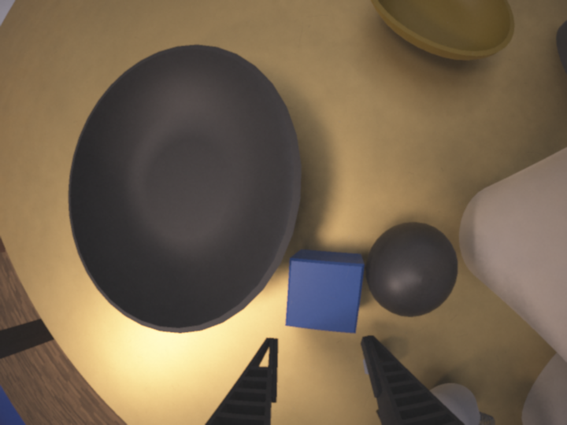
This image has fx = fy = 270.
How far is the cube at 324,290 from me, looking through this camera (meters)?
0.111
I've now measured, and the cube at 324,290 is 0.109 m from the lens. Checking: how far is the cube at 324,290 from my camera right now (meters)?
0.109
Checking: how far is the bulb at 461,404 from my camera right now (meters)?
0.094
